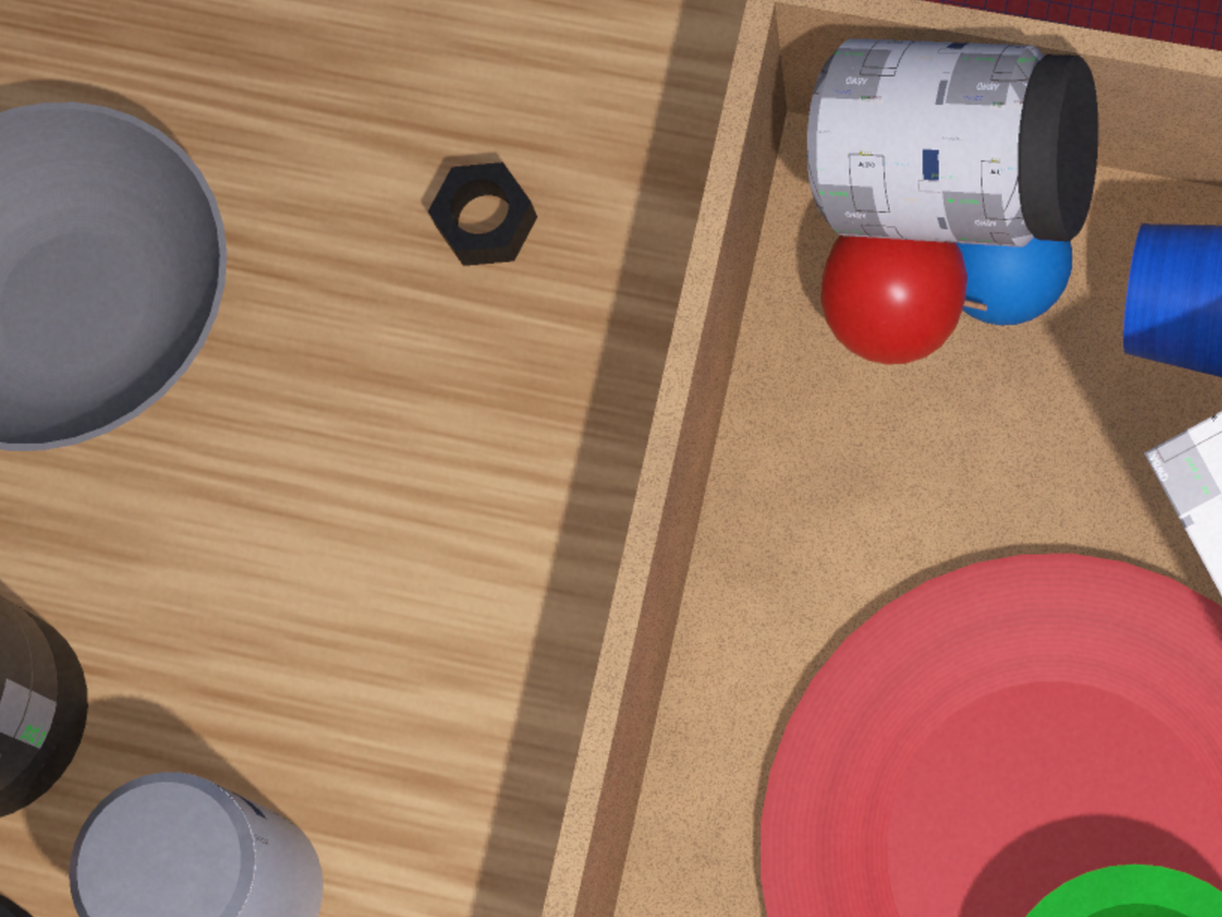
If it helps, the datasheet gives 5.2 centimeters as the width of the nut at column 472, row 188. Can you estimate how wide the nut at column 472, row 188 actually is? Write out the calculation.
Physical size ≈ 5.2 cm (given)
No estimate is needed, so the answer is 5.2 cm.
